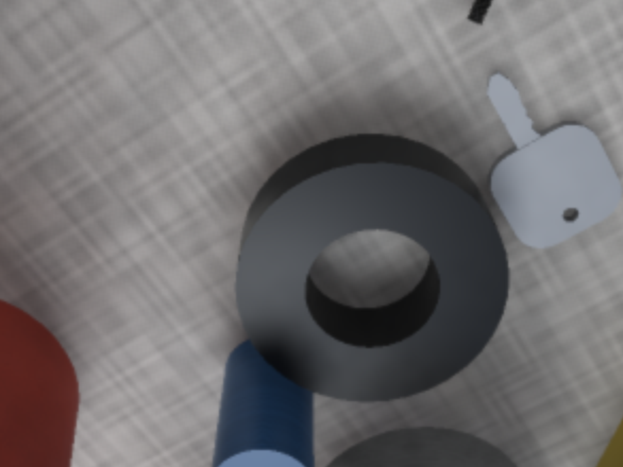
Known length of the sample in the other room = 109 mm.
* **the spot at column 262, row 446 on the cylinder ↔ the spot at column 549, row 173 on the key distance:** 94 mm
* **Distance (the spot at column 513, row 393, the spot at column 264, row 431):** 81 mm
